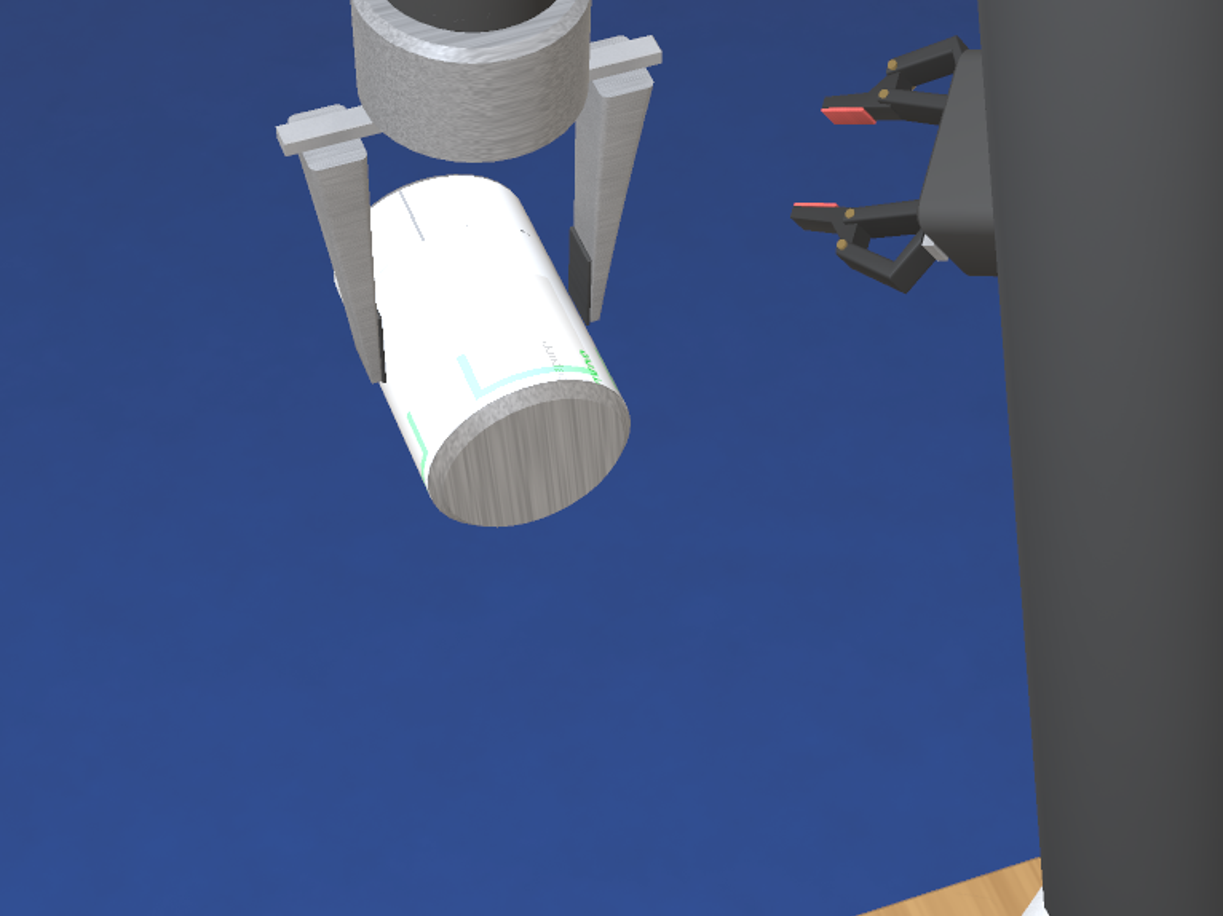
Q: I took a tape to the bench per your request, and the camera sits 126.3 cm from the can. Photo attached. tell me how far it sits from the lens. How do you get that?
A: Depth = 126.3 cm (given)
So the depth is 126.3 cm.
